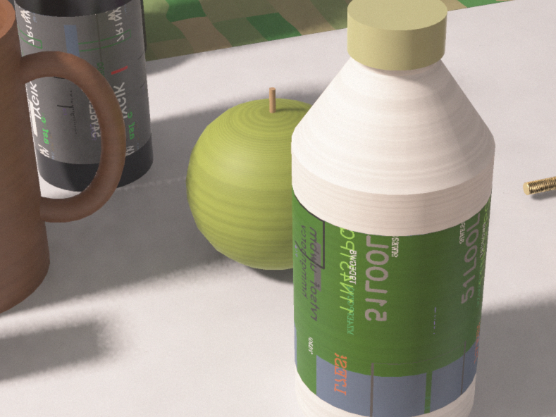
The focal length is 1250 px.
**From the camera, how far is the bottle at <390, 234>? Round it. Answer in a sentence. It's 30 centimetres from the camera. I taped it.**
No need to estimate: it's 30 centimetres.

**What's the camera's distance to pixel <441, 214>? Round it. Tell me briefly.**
30 centimetres.

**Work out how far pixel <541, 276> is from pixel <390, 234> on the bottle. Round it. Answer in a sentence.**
It comes to 12 centimetres.

